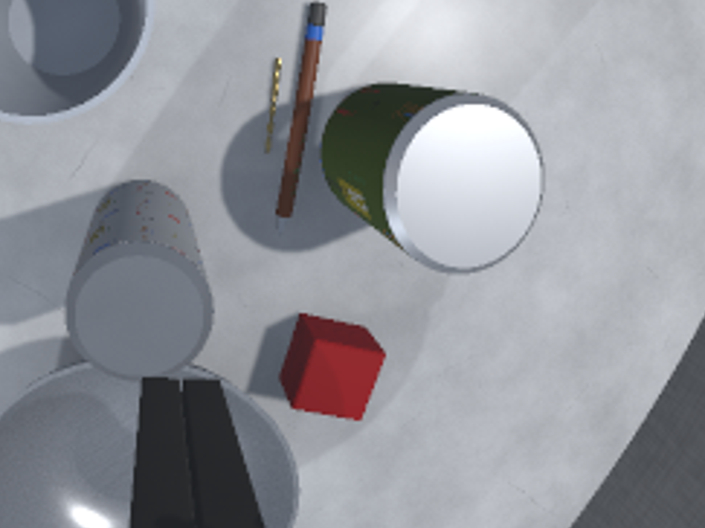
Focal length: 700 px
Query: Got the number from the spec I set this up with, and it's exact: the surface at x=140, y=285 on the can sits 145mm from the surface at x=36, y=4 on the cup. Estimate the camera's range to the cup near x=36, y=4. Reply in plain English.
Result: 248mm from the camera.
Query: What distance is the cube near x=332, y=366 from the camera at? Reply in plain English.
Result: It's 298mm away.
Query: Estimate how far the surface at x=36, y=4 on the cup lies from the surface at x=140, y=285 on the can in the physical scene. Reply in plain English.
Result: Using the given value, 145mm.
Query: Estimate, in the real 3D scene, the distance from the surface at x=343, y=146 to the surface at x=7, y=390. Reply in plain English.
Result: It comes to 191mm.
